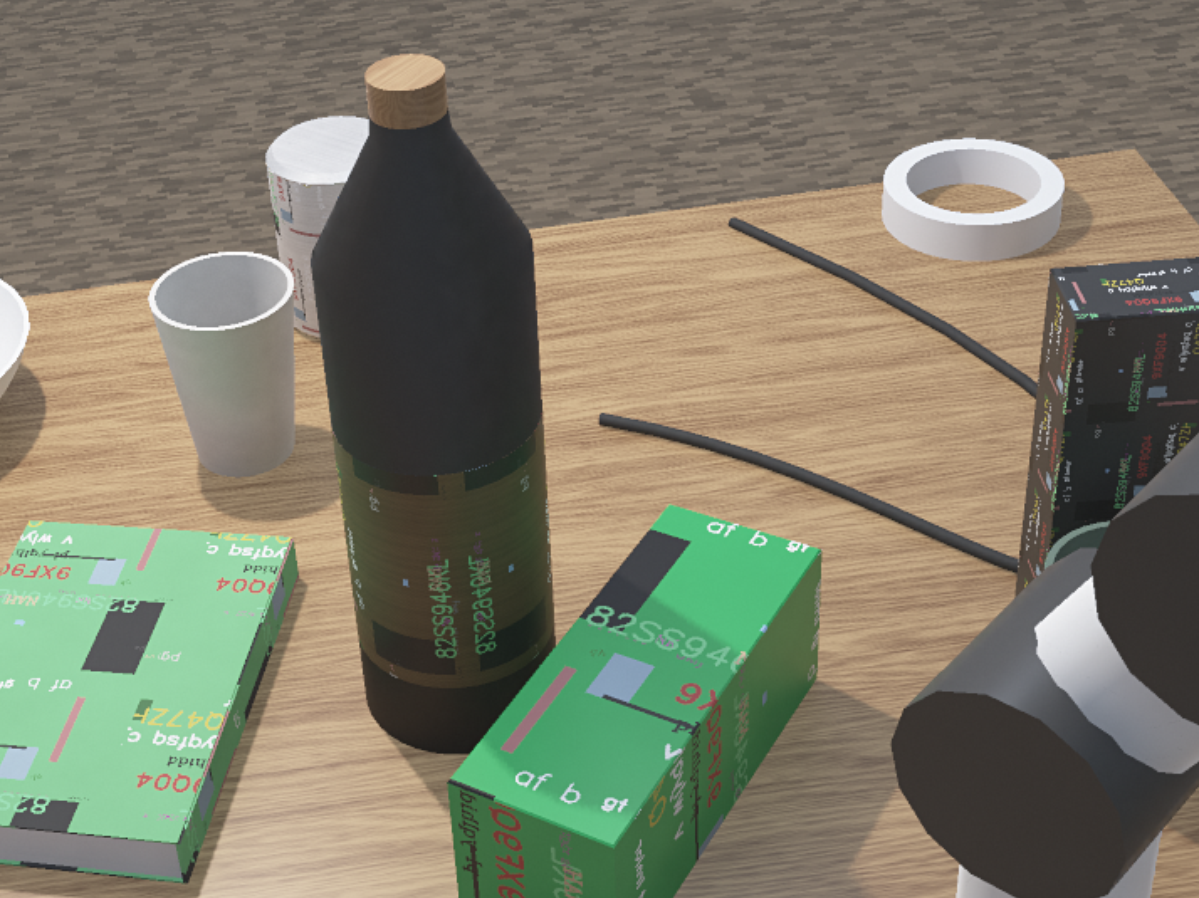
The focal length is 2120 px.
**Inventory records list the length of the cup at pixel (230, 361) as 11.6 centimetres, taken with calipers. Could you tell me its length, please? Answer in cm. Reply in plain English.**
It's 11.6 cm long.

